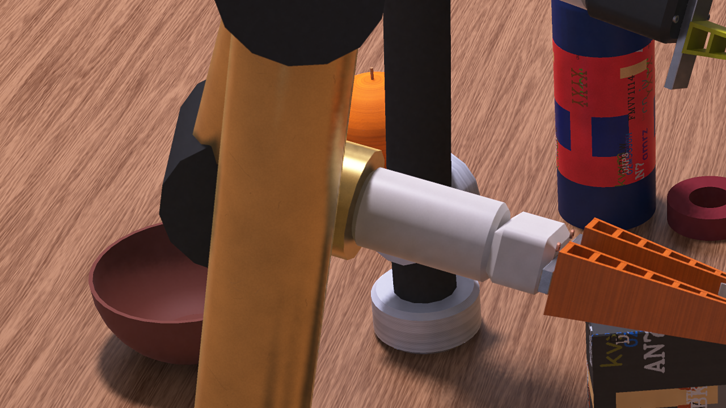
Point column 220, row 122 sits 115.6 cm from the camera.
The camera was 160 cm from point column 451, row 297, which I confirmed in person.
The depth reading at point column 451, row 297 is 160 cm.
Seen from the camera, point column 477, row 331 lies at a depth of 162.3 cm.
